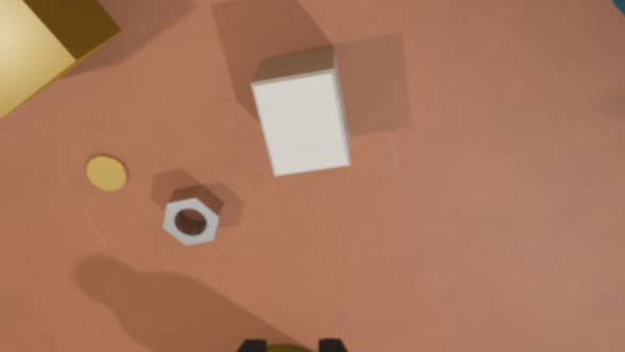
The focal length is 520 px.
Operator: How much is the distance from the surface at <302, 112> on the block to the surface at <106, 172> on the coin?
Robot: 4.5 in
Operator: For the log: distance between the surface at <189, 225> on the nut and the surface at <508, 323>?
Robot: 7.4 in
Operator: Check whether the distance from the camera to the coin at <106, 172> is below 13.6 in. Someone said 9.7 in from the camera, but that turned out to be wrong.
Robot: Yes
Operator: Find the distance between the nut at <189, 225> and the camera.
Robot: 10.6 in
